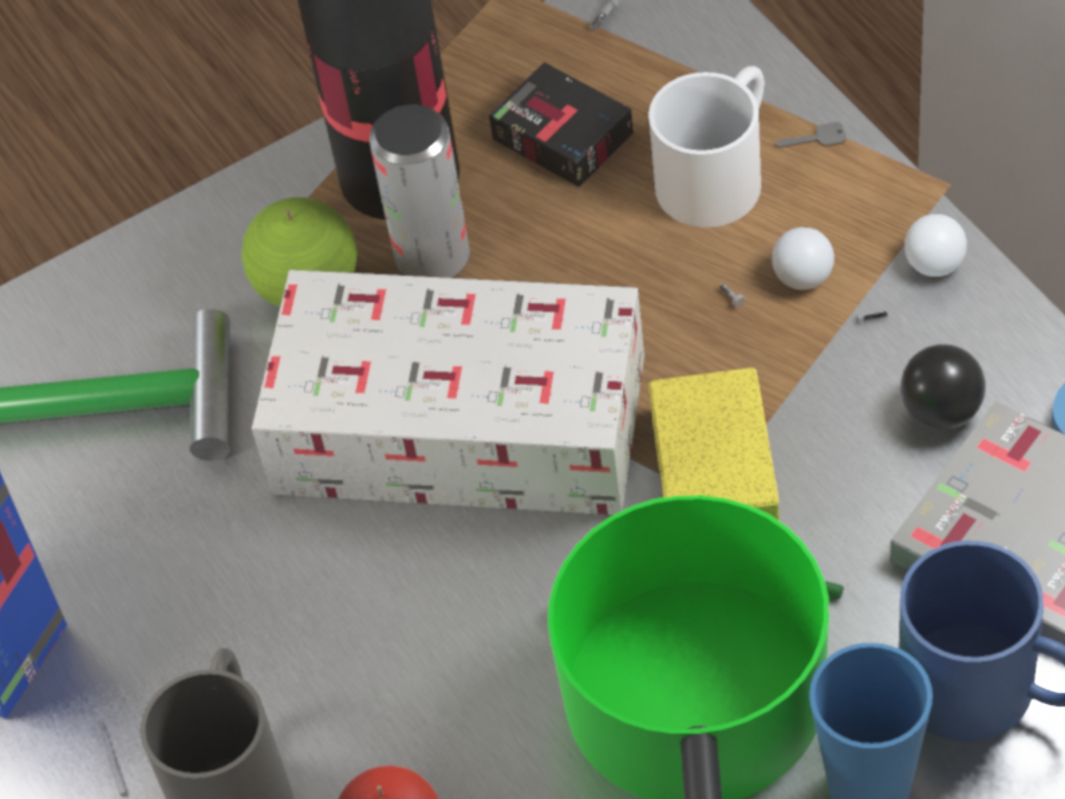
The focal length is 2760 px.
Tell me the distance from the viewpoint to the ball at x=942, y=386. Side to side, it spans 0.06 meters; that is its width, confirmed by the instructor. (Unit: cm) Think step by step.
Real size = 6.0 cm, as given
Opposite edges: (900, 386), (985, 386)
Size in the image = 985 - 900 = 85 px
Distance from the camera = focal length * real size / size in the image = 2760 * 6.0 / 85 = 194.8 cm
